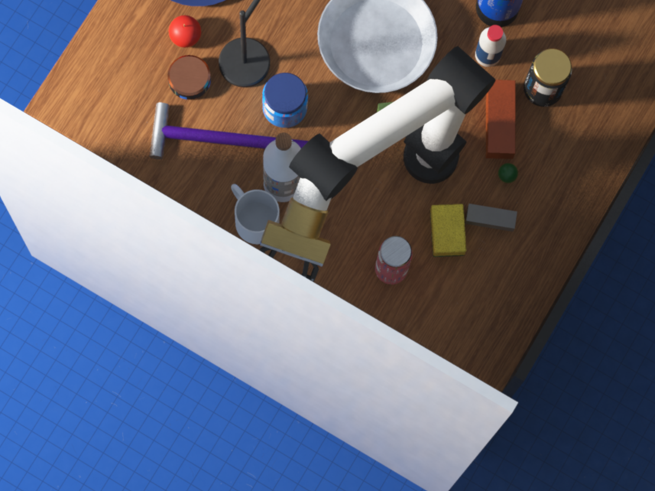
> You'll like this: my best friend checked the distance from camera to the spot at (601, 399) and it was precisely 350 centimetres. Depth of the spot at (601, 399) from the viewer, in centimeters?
350 centimetres from the camera.
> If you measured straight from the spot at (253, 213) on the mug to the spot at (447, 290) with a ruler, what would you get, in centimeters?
I get 31 centimetres.
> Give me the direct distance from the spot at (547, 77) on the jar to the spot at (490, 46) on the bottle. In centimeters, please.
I get 10 centimetres.
